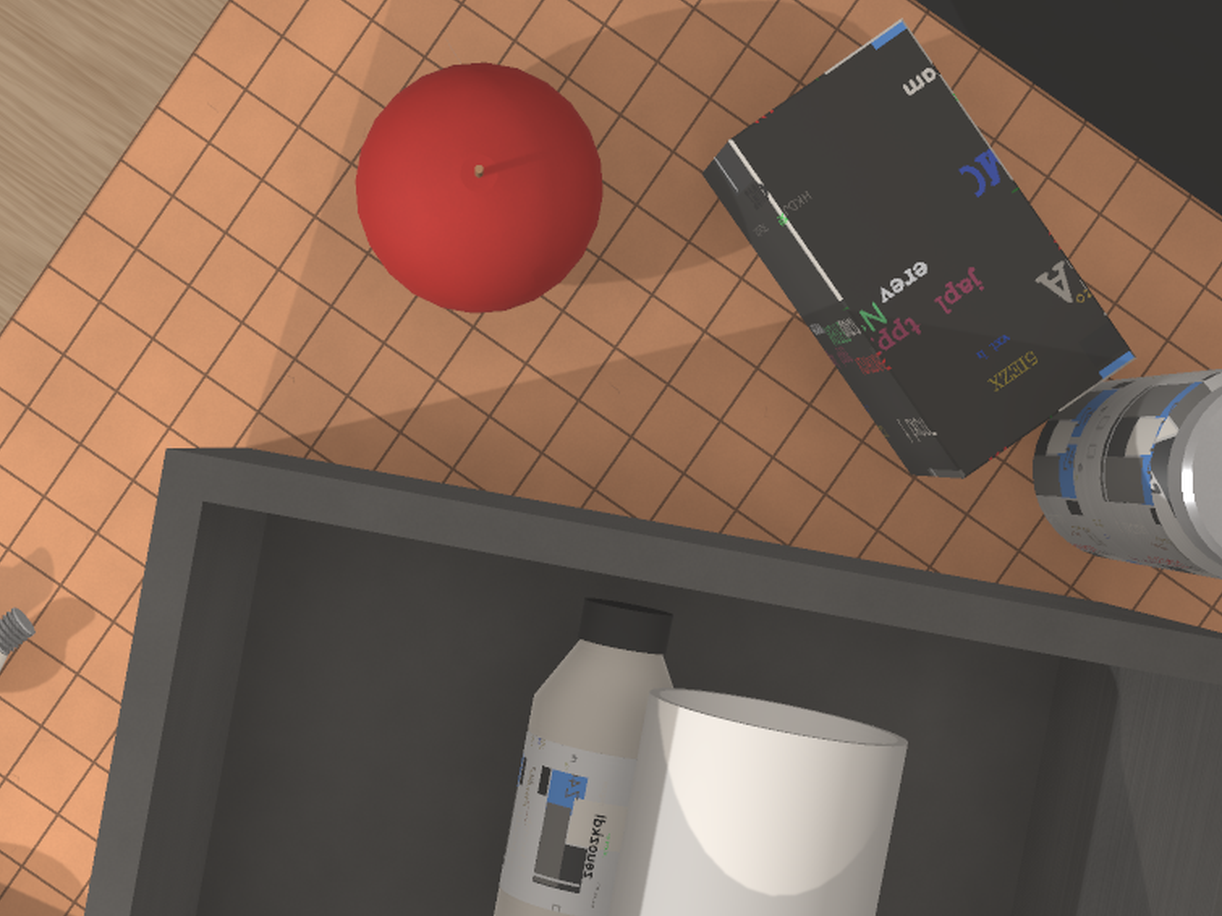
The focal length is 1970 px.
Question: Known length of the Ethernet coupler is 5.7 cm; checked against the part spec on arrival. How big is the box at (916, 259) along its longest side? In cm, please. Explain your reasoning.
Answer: Depth ≈ 59.9 cm
Endpoints: (798, 91), (1033, 429)
Size in the image = √((1033 − 798)² + (429 − 91)²) = 412 px
Actual size = depth × size in the image / focal length = 59.9 × 412 / 1970 = 12.5 cm
